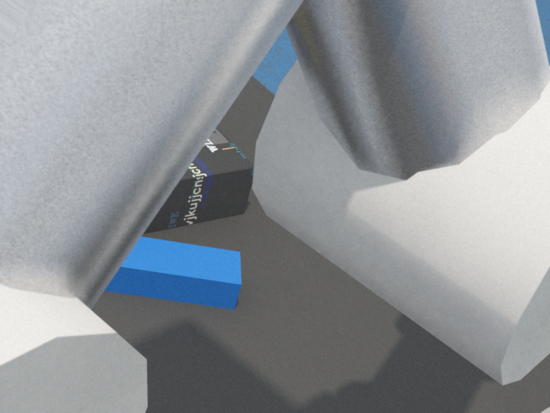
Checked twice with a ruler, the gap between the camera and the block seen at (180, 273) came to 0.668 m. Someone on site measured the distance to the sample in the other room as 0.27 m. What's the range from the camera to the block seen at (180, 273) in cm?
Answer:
66.8
